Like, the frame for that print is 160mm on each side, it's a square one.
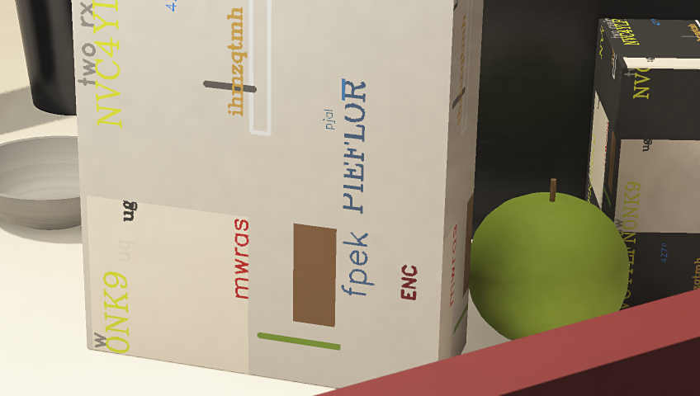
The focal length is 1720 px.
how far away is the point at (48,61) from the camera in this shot 1031mm
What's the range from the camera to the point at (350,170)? 695mm
